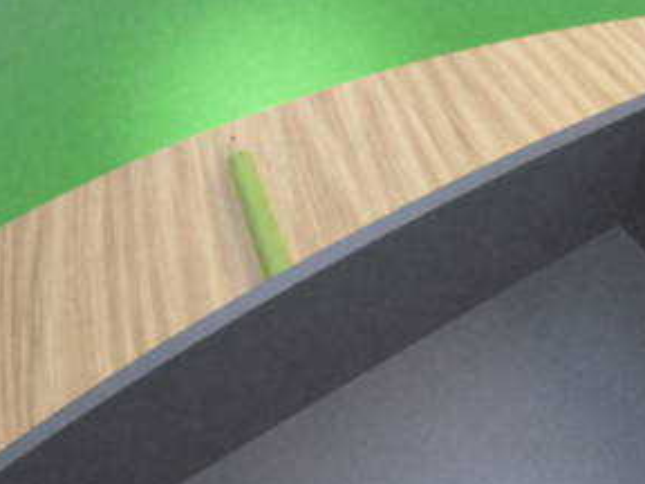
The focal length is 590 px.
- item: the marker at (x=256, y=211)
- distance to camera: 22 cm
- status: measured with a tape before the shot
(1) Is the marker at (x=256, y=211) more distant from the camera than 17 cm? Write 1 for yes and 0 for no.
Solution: 1
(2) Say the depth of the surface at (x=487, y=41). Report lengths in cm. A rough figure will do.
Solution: 130
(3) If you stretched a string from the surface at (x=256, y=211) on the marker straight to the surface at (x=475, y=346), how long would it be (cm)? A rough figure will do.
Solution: 9
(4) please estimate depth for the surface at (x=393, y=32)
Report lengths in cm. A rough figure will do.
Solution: 138
